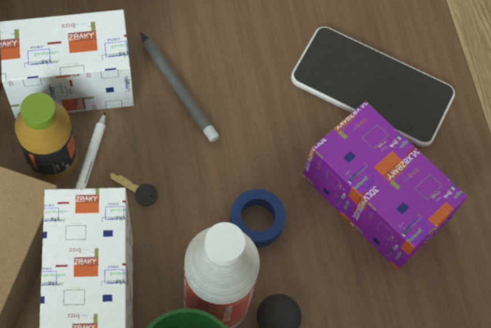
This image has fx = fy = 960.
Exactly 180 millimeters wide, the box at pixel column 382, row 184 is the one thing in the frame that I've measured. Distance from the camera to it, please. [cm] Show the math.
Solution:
Real size = 18.0 cm (your figure)
Opposite edges: (329, 131), (434, 234)
Apparent size = sqrt((434 - 329)^2 + (234 - 131)^2) = 147 px
Depth = focal length * real size / apparent size = 960 * 18.0 / 147 = 117.6 cm
